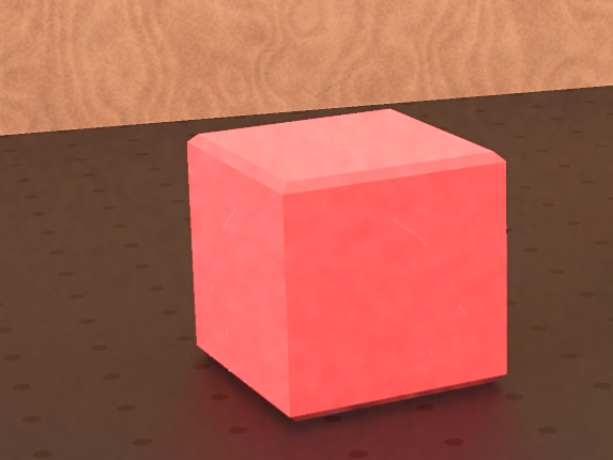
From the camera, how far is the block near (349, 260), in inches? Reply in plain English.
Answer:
Its depth is about 10.9in.
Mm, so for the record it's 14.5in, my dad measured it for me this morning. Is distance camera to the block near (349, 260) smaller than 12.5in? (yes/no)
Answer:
No.
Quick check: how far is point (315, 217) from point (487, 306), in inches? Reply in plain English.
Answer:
Straight line: 1.7in.
